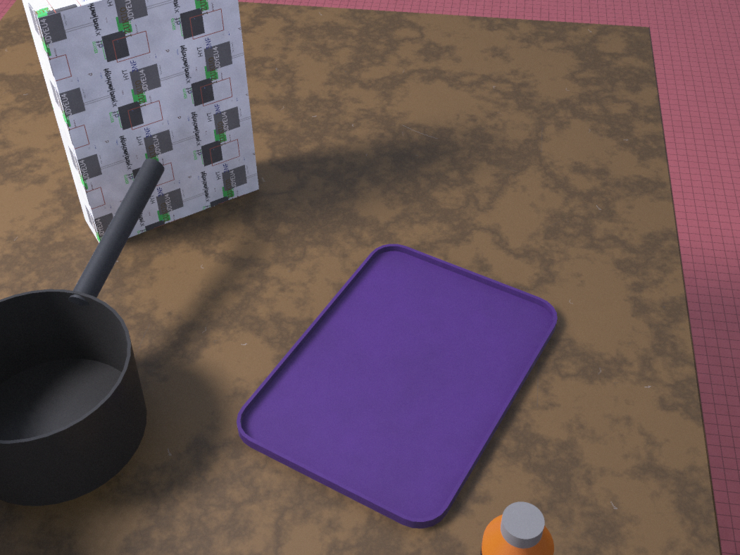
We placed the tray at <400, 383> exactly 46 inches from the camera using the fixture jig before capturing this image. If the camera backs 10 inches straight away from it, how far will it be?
Going by the figure you gave, it's 56 inches.

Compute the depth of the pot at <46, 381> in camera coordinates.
The depth is 46.1 inches.

